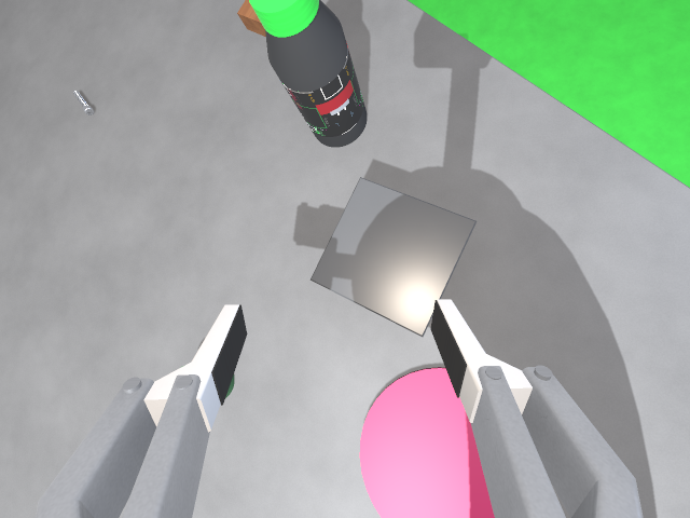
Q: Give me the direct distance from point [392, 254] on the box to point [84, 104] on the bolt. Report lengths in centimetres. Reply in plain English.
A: Roughly 33.9 cm.
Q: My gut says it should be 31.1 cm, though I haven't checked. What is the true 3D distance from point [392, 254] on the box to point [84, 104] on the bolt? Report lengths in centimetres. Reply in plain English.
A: About 33.9 cm apart.
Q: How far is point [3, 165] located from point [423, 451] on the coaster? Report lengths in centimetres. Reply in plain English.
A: Around 47.2 cm, point to point.
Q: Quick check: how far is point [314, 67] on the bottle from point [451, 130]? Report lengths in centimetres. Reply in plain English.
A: Looks like 10.6 cm.
